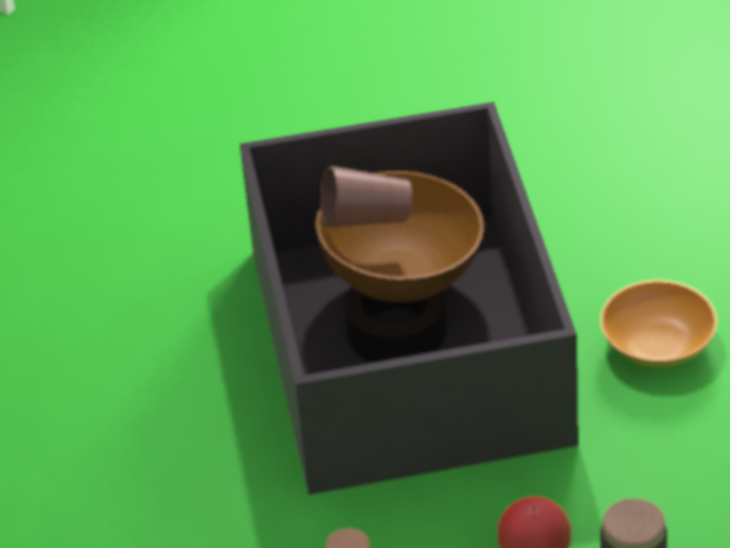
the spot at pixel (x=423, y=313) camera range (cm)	300
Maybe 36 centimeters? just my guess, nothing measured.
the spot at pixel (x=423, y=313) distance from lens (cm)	300
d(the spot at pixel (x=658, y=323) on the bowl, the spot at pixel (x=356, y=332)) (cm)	35
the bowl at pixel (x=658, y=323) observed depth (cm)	303
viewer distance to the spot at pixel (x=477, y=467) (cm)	289
